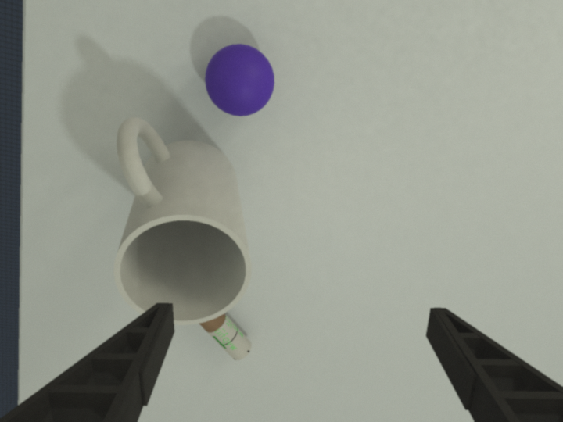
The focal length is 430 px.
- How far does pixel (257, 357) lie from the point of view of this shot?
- Pixel (257, 357) sits 410 mm from the camera.
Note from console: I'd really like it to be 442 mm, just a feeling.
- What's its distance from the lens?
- Pixel (257, 357) sits 410 mm from the camera.
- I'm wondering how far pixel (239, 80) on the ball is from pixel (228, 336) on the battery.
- Measured point to point, pixel (228, 336) on the battery and pixel (239, 80) on the ball are 218 mm apart.
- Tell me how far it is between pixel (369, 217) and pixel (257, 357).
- A straight line from pixel (369, 217) to pixel (257, 357) would be 173 mm long.
